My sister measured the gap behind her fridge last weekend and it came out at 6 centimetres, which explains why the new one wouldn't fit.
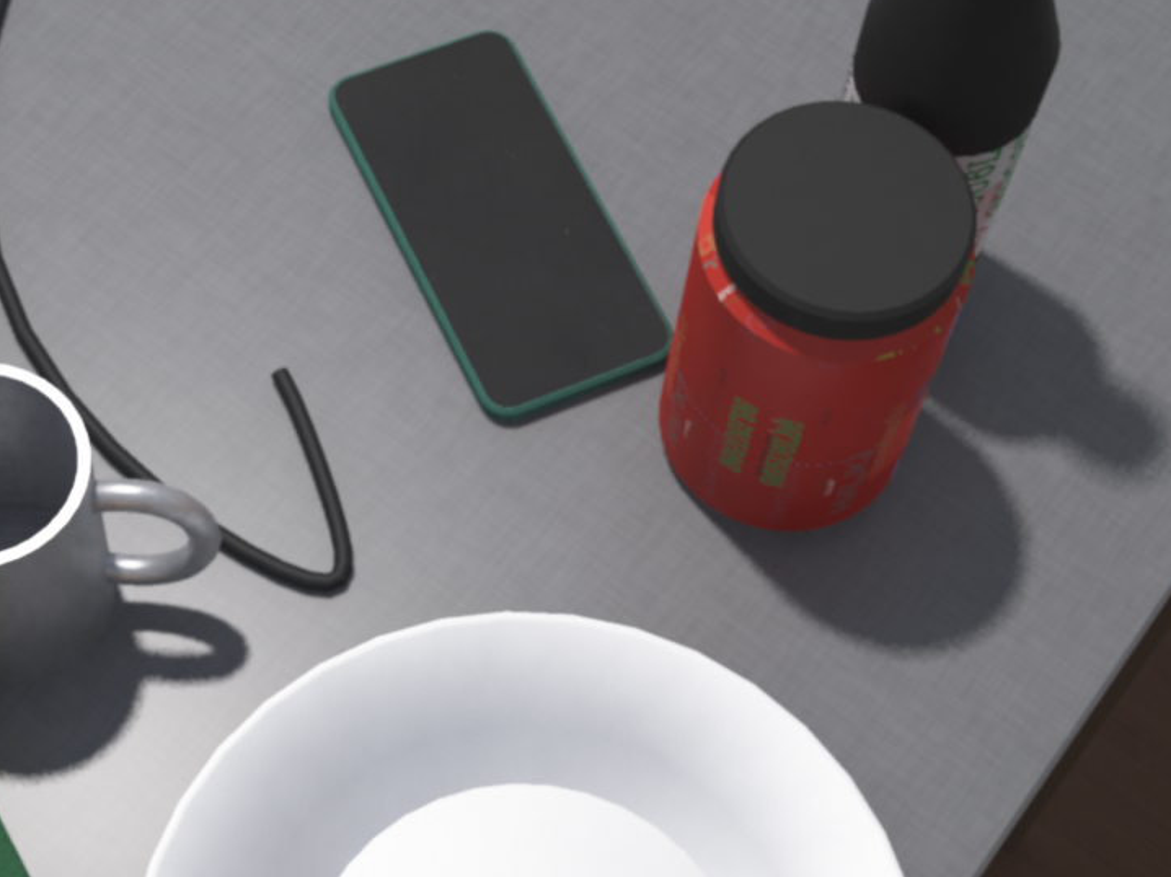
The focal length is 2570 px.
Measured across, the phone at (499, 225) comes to 7.3 centimetres.
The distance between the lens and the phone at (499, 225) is 89.6 centimetres.
